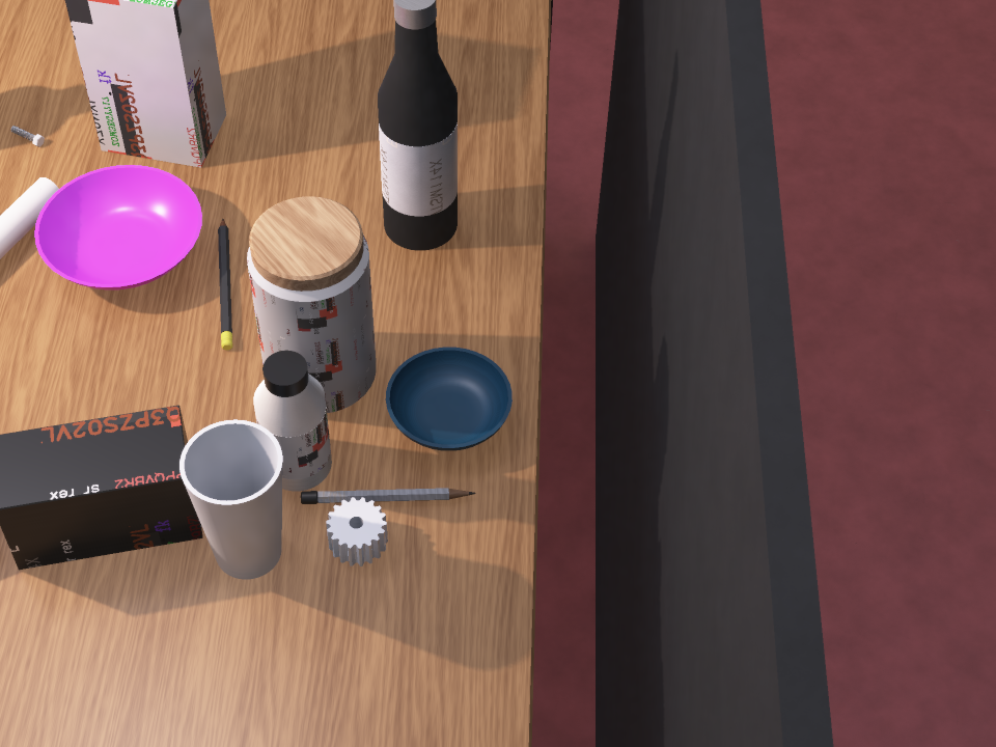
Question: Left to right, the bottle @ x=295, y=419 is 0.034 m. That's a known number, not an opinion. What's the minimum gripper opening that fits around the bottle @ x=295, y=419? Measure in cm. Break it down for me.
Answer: Actual size ≈ 3.4 cm (as stated)
No estimate is needed, so the answer is 3.4 cm.
